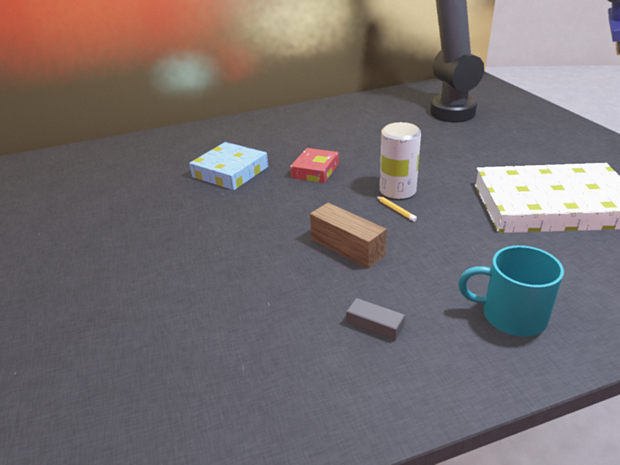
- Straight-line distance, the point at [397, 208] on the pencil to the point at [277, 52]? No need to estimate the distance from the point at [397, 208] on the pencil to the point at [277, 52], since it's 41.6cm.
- 41.6cm
